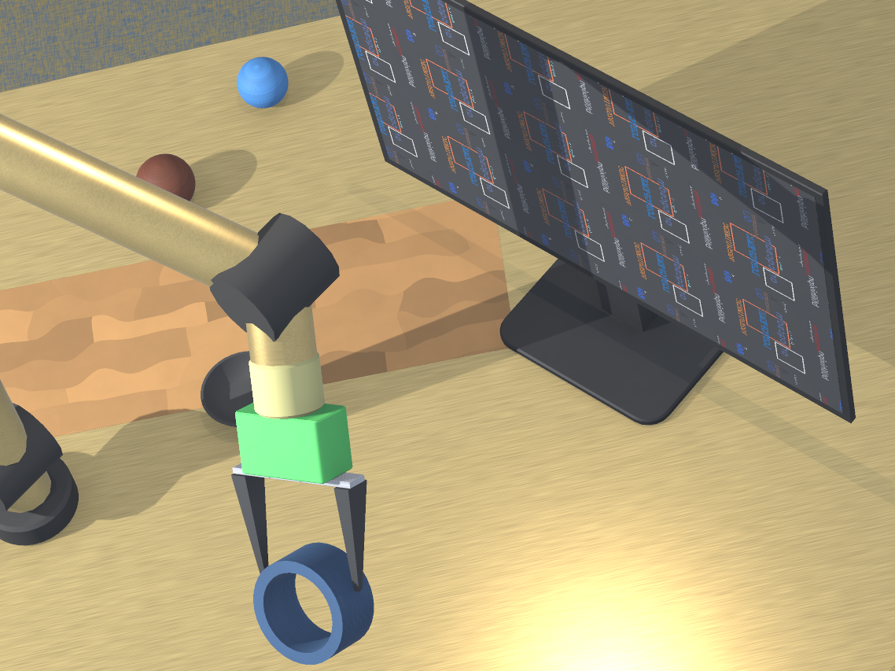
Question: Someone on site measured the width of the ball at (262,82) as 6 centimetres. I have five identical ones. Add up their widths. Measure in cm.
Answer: 30

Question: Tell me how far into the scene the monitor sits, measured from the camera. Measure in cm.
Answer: 338

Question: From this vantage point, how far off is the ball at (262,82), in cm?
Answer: 382

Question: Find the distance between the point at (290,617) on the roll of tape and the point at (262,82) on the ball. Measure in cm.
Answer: 95

